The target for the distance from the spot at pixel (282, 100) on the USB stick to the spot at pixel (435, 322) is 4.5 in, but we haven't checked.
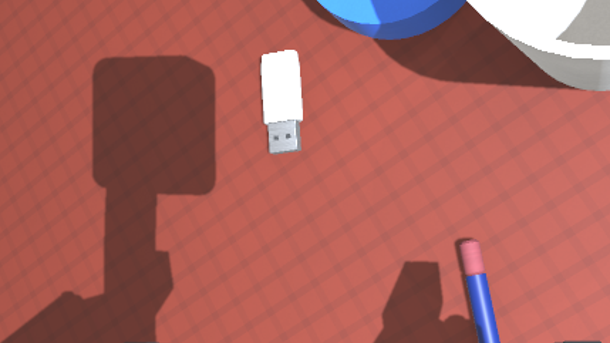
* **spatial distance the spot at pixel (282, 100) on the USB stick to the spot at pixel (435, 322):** 4.1 in
